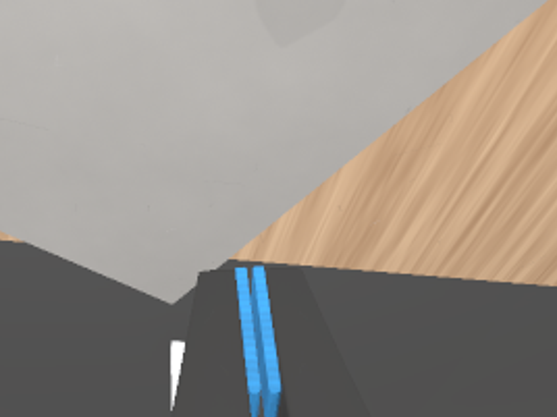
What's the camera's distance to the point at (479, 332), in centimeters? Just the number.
237
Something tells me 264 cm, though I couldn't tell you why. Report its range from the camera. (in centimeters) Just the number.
237
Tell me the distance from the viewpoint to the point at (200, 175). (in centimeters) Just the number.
36
